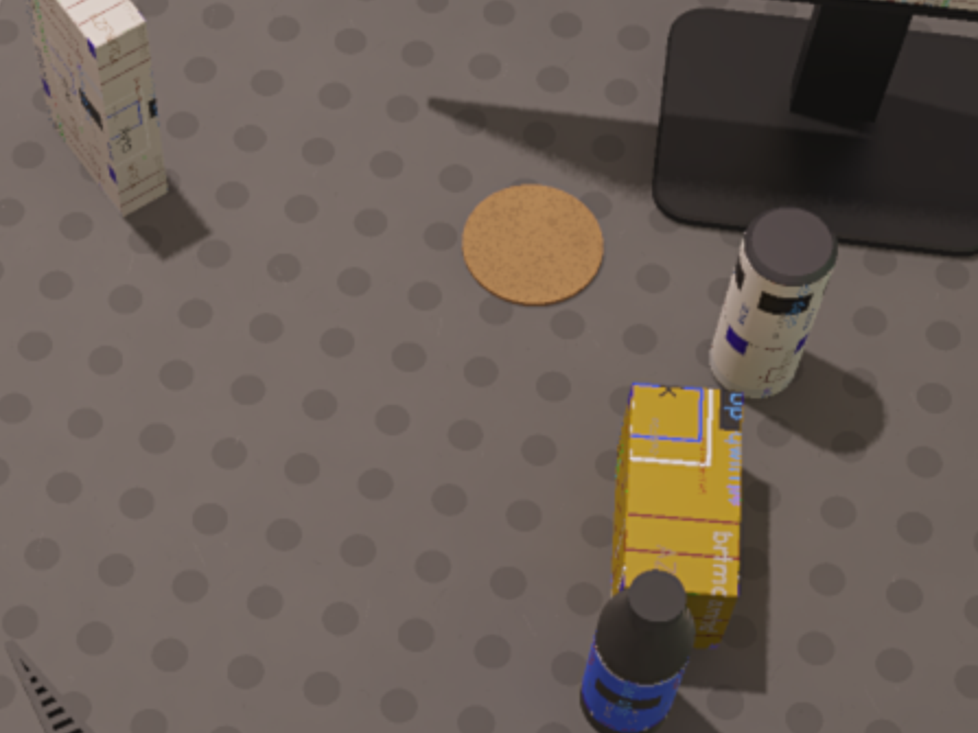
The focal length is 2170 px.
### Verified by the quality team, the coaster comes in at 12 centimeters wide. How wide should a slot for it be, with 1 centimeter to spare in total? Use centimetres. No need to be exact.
13

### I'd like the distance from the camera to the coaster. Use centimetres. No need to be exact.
186

